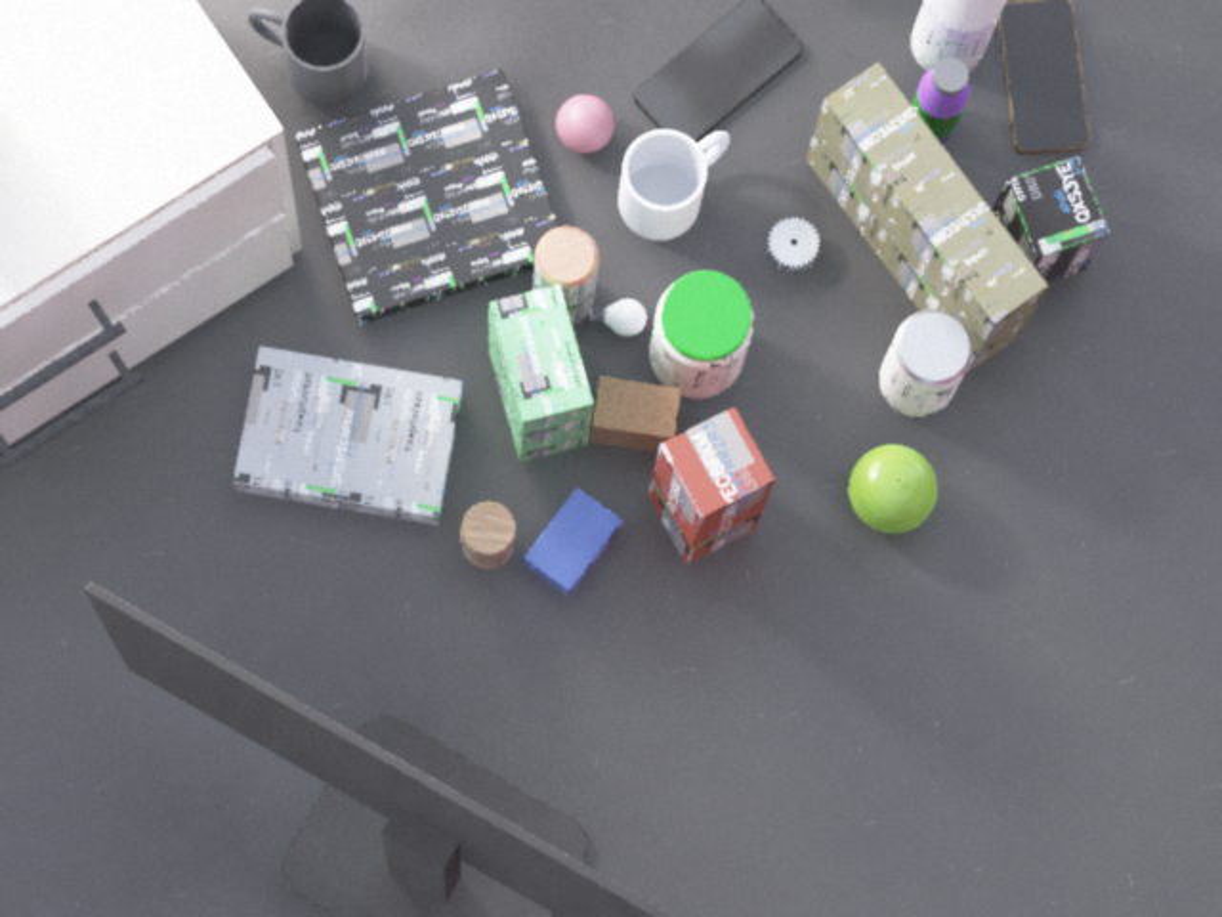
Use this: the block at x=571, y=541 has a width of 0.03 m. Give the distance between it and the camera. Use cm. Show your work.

True span ~ 3.0 cm, as given
Endpoints: (550, 525), (595, 558)
Span in the image = sqrt((595 - 550)**2 + (558 - 525)**2) = 56 px
Focal length ~ 3620 px
Distance = focal length * true span / span in the image = 3620 * 3.0 / 56 = 193.9 cm
